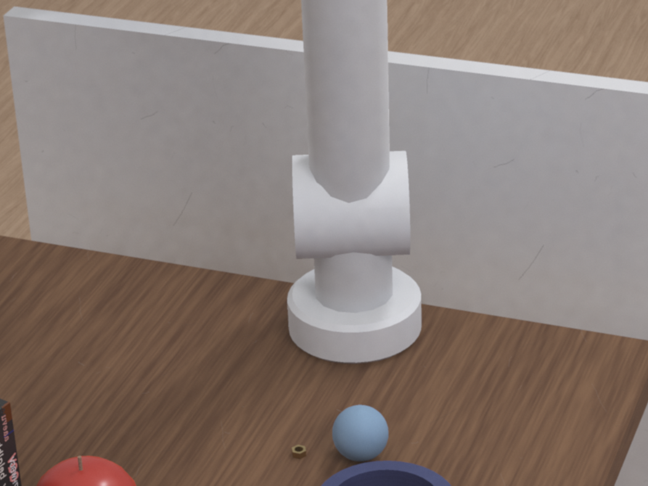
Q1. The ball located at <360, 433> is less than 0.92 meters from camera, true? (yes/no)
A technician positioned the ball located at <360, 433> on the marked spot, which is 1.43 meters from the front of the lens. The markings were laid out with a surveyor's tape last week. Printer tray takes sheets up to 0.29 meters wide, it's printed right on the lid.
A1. no

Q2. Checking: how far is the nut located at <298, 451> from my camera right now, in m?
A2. 1.47 meters

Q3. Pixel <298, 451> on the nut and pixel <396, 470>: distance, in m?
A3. 0.09 meters

